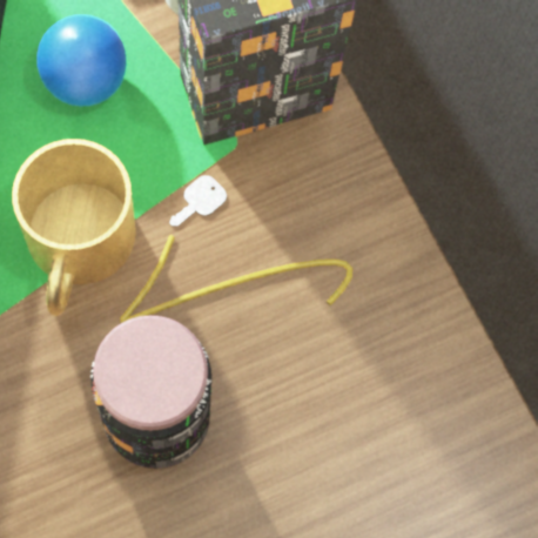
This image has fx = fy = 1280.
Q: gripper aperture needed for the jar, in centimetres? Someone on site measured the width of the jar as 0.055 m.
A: 5.5 centimeters
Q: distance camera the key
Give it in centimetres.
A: It's 71.7 centimeters away.
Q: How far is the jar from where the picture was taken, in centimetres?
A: 58.1 centimeters from the camera.
